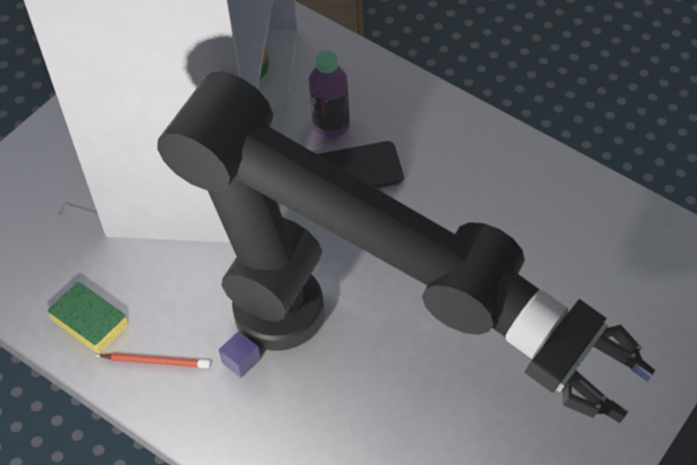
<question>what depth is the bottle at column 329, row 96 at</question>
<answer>5.7 feet</answer>
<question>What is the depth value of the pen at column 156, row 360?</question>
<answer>5.2 feet</answer>
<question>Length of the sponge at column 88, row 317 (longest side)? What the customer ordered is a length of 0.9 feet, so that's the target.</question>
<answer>0.3 feet</answer>
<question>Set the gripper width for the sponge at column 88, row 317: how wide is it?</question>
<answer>0.2 feet</answer>
